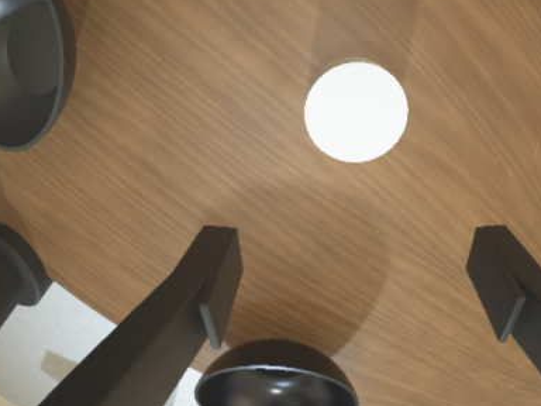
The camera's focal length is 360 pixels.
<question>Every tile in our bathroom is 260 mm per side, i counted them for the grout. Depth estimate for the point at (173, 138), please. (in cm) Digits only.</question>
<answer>21.4</answer>
